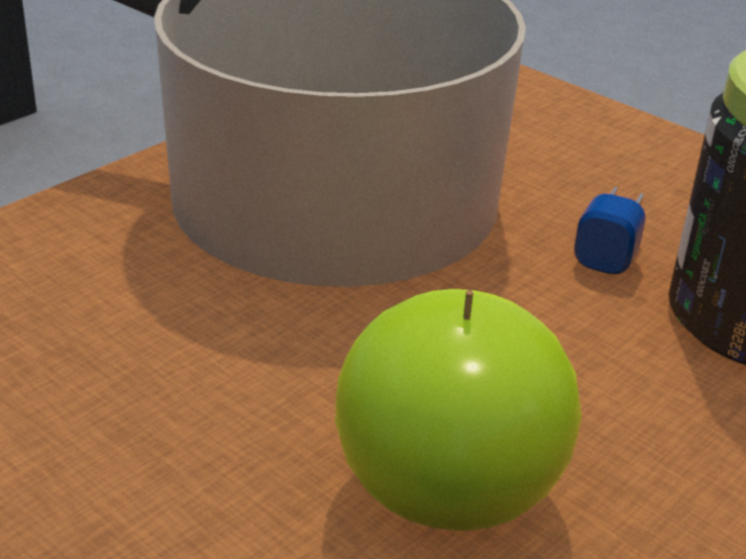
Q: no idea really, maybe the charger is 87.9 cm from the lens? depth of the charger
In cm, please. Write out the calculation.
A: Actual span: about 2.8 cm
Opposite edges: (579, 222), (641, 237)
Span in pixels = sqrt((641 - 579)^2 + (237 - 222)^2) = 64 px
Focal length: about 1190 px
Distance from the camera = focal length * actual span / span in pixels = 1190 * 2.8 / 64 = 52.1 cm
